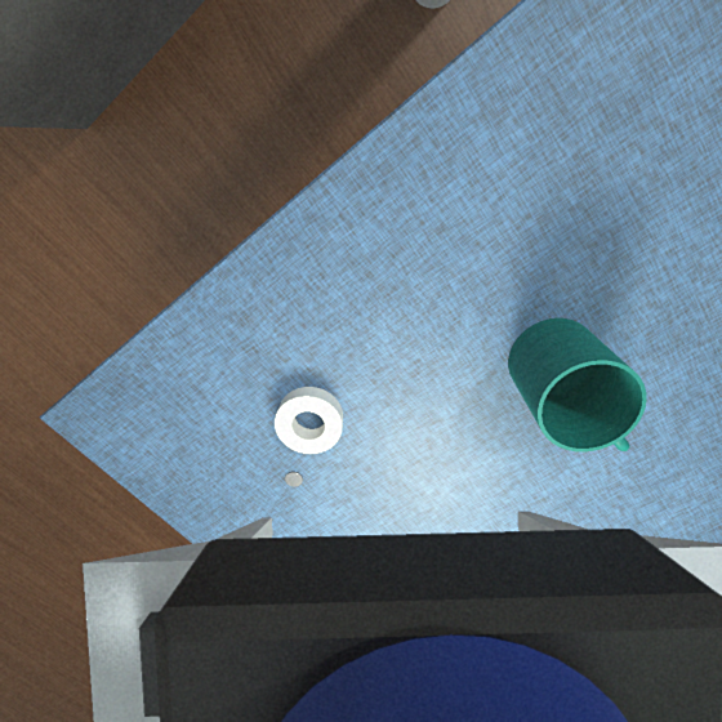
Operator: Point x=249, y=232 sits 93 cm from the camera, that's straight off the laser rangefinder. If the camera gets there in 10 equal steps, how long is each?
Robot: That would be 9.3 cm.
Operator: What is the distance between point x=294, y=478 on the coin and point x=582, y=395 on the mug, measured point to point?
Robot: Straight line: 27.1 cm.
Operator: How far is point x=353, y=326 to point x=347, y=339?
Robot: I get 1.3 cm.
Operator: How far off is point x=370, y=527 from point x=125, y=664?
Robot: Straight line: 42.2 cm.
